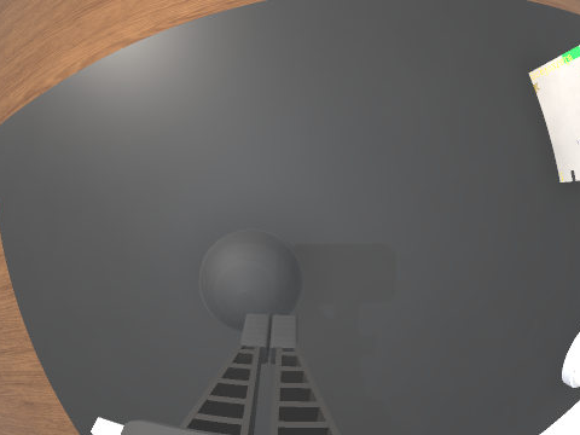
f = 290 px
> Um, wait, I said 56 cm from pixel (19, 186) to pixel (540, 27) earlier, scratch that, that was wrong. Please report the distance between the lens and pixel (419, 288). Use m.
0.22 m.
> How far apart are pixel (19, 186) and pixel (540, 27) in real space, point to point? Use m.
I get 0.641 m.
